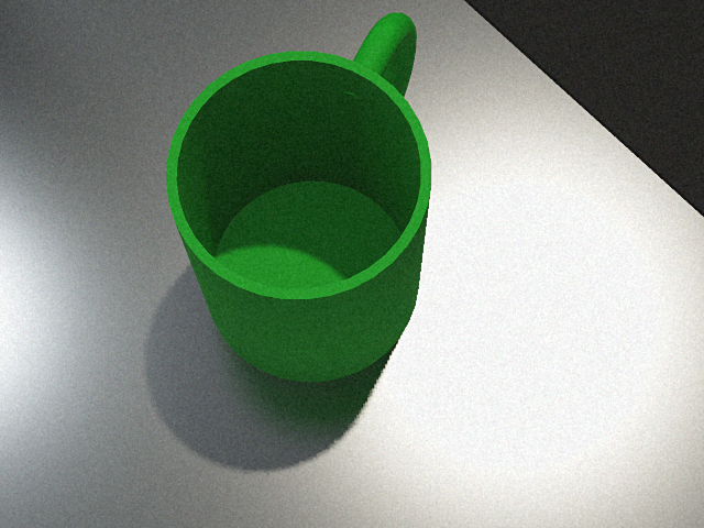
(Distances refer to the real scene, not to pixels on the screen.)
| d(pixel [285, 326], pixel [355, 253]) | 3.3 in |
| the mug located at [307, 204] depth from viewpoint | 19.5 in |
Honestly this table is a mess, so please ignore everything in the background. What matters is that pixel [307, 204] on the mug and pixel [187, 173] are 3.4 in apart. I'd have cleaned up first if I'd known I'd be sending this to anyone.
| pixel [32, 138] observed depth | 19.9 in |
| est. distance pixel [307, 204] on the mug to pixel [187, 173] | 3.4 in |
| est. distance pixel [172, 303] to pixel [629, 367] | 6.1 in |
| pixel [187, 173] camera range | 16.2 in |
